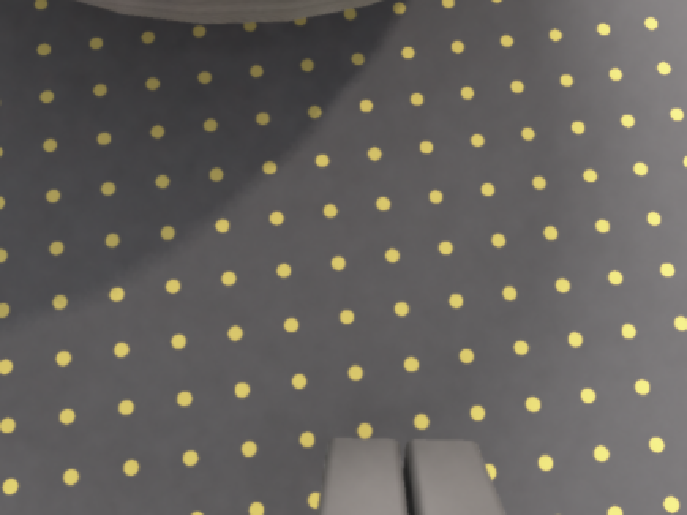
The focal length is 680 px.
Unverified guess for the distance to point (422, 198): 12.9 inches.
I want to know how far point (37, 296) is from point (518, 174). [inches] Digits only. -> 3.2
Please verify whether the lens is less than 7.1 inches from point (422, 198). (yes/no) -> Yes.
